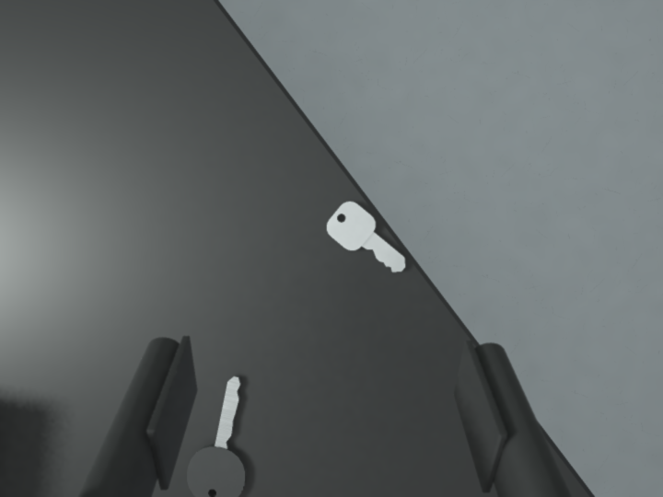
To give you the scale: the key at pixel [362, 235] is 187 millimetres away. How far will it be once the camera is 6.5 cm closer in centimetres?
12.2
